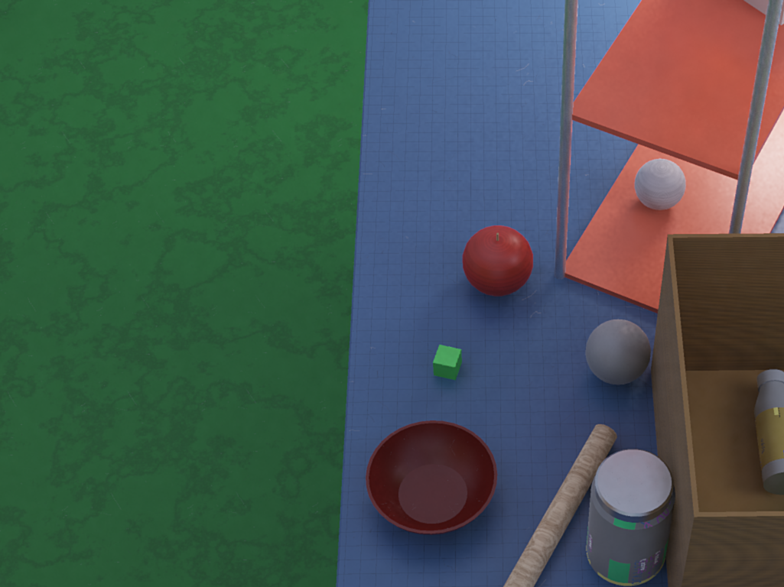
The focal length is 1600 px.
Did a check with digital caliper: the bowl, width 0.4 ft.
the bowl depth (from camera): 5 ft
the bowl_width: 0.4 ft
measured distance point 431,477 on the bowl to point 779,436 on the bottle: 1.1 ft
